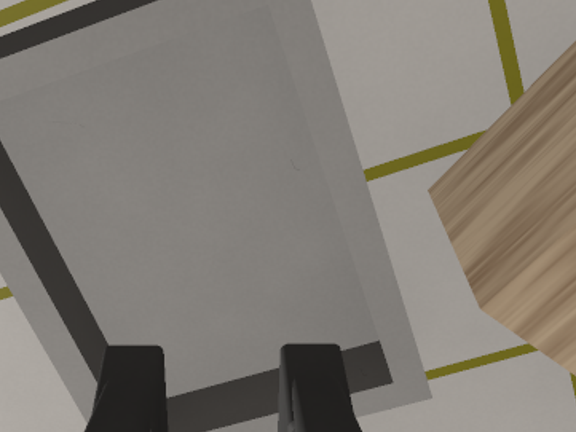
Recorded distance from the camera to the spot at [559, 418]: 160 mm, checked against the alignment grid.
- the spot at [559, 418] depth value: 160 mm
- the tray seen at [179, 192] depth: 130 mm
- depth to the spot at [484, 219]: 118 mm
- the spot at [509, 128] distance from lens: 126 mm
